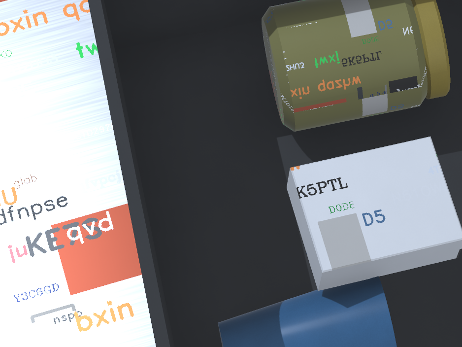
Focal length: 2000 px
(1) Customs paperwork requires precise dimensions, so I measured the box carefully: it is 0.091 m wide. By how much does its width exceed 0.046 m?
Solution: 0.045 m.
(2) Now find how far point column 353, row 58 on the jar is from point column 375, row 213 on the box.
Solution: 0.118 m.
